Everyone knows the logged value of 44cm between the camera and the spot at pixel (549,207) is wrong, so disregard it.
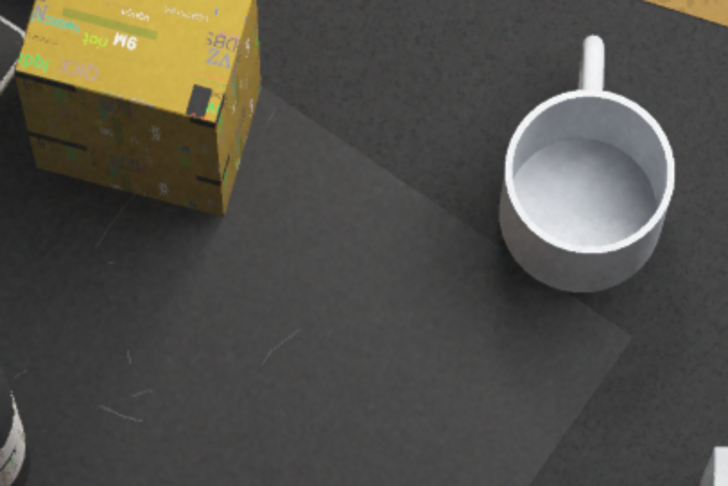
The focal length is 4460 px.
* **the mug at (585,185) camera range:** 219cm.
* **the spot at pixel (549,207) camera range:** 219cm.
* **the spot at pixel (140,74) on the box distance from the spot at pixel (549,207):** 26cm.
